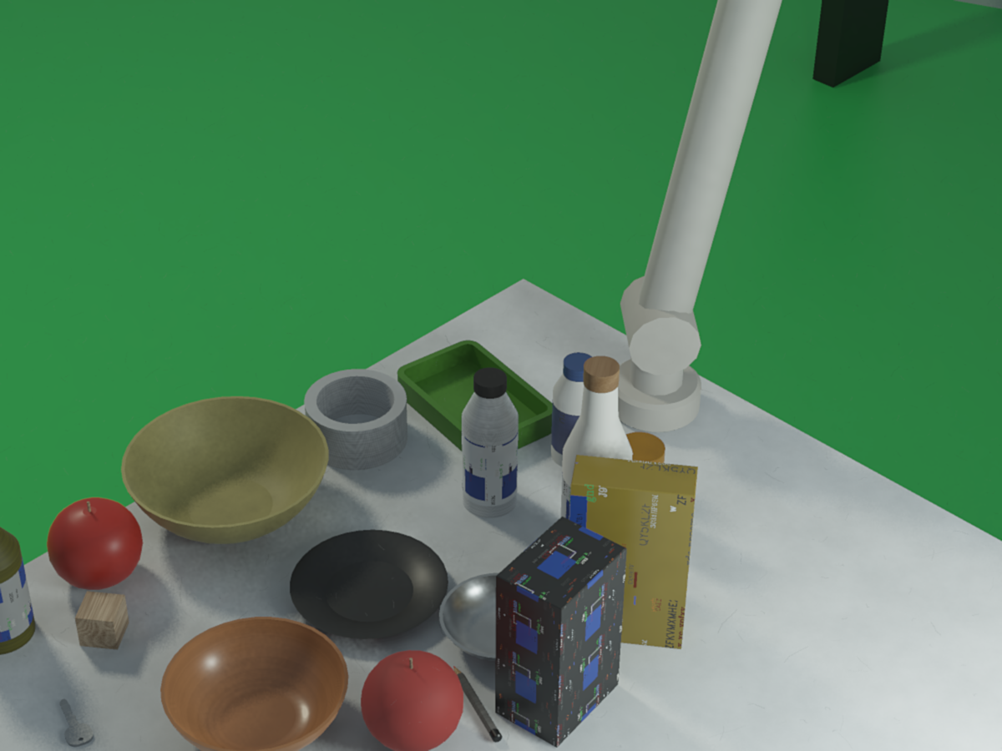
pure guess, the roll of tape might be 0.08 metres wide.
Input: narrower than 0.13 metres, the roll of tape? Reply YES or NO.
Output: YES
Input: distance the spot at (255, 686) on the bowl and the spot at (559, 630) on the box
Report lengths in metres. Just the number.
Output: 0.29
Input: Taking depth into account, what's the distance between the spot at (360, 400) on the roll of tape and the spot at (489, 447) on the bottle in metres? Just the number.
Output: 0.21
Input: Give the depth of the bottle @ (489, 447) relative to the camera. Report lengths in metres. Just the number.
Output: 1.71
